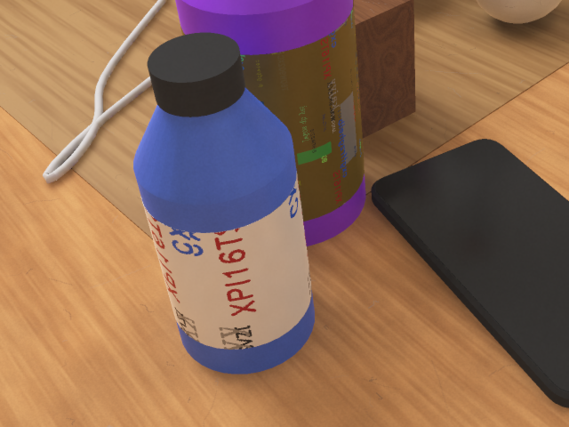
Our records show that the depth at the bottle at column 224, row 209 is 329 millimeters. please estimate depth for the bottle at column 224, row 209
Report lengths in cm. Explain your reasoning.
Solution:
Distance from the camera ≈ 32.9 cm (as stated)
Answer: 32.9 cm
